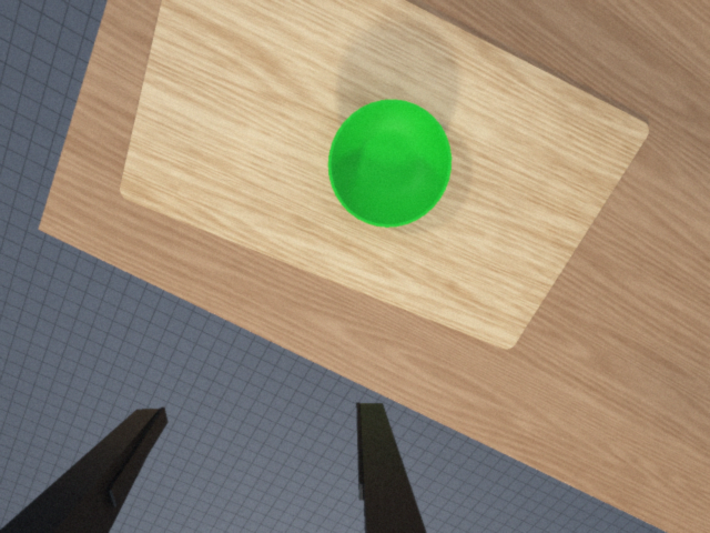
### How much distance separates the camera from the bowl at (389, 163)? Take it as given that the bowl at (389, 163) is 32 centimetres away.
32 centimetres, as you mentioned.

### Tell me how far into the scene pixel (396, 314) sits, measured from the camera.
The depth is 37.1 centimetres.

